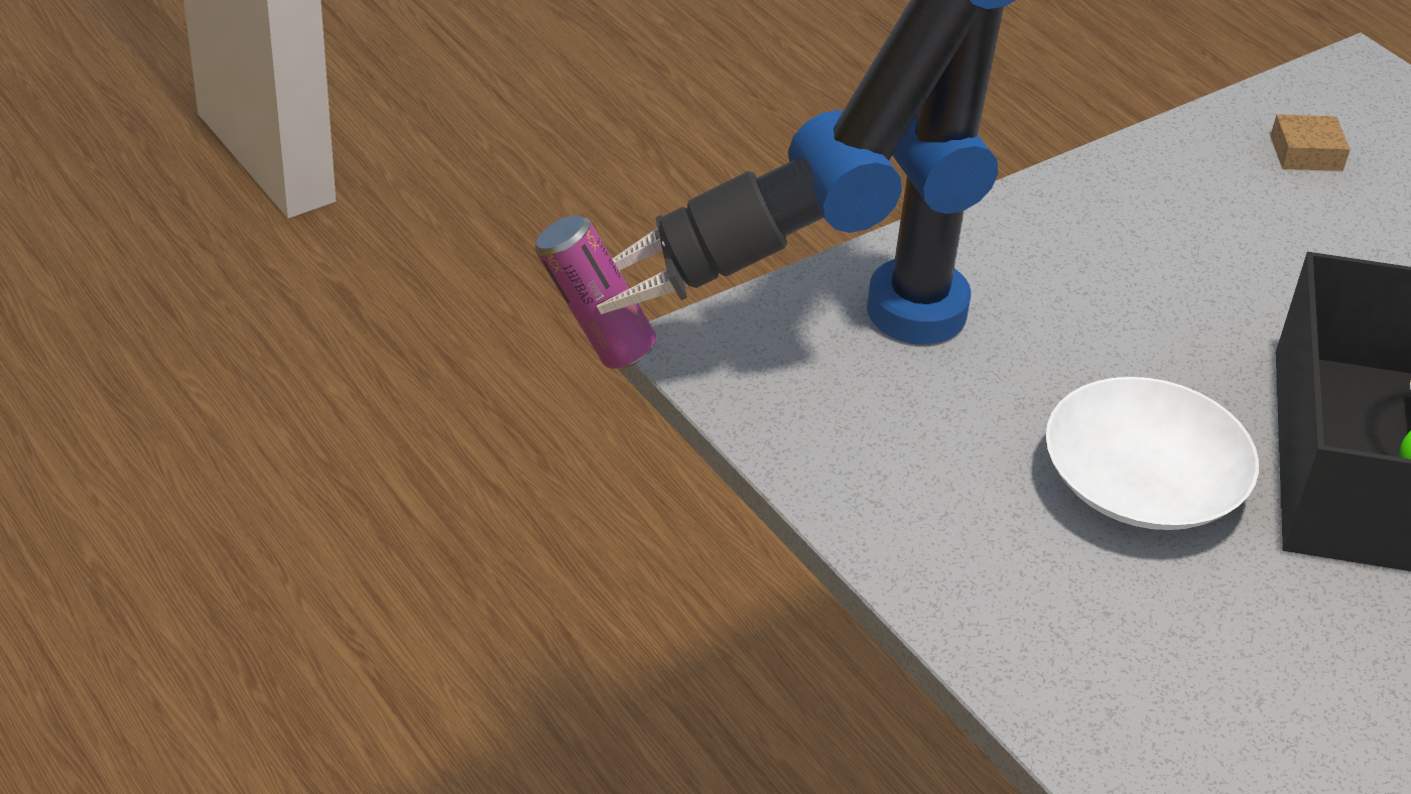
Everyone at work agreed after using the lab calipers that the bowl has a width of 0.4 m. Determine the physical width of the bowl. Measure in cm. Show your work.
Actual span = 40.0 cm (your figure)
No estimate is needed, so the answer is 40.0 cm.
